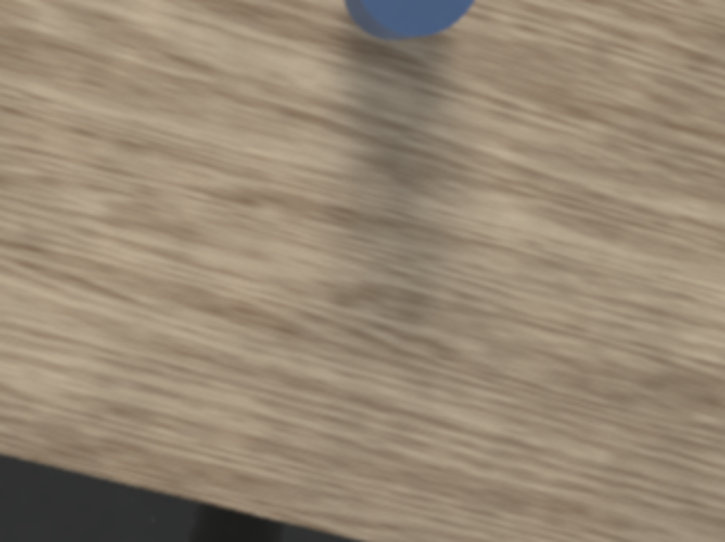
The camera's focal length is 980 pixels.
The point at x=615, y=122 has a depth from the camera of 41.3 cm.
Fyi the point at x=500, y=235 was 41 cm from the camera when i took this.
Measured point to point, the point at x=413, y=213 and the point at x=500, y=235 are 3.7 cm apart.
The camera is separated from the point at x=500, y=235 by 41 cm.
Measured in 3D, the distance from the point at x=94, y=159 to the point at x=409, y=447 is 18 cm.
